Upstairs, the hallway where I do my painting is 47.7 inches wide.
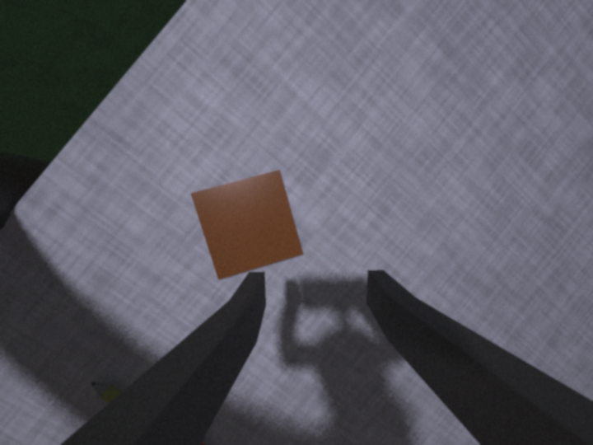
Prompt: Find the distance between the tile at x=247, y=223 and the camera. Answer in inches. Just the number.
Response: 8.4

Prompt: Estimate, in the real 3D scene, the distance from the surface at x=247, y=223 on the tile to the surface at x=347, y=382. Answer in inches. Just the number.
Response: 7.8

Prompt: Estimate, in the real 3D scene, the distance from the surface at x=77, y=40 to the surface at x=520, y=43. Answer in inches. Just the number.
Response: 29

